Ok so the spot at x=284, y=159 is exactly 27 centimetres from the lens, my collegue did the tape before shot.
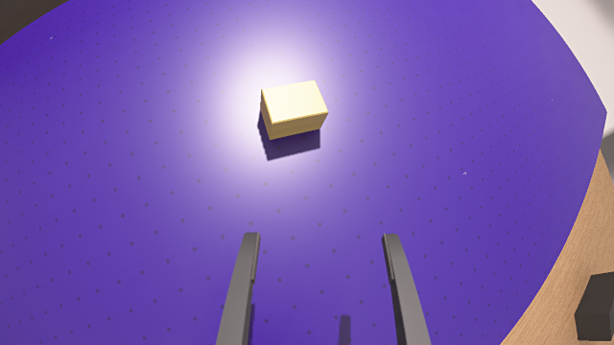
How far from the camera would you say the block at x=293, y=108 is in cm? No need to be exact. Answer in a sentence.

That's 25 centimetres.

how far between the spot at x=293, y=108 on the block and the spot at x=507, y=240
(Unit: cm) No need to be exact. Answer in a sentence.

I get 34 centimetres.

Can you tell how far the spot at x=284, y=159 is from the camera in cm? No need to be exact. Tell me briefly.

27 centimetres from the camera.

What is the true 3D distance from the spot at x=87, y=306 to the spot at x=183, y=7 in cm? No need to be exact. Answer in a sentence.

I get 41 centimetres.

